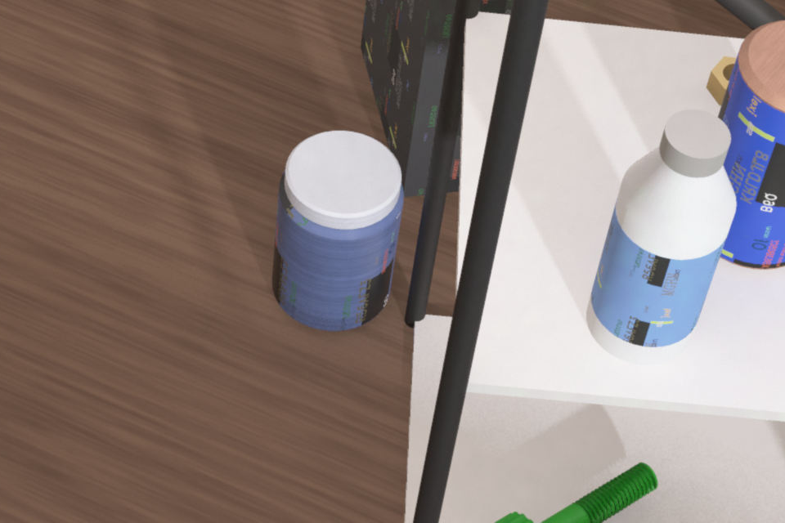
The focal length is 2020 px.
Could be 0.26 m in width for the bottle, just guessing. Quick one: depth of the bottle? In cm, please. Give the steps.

Actual span ≈ 5.3 cm
Endpoints: (612, 218), (720, 254)
Span in pixels = √((720 - 612)² + (254 - 218)²) = 114 px
Depth = focal length · actual span / span in pixels = 2020 · 5.3 / 114 = 93.9 cm
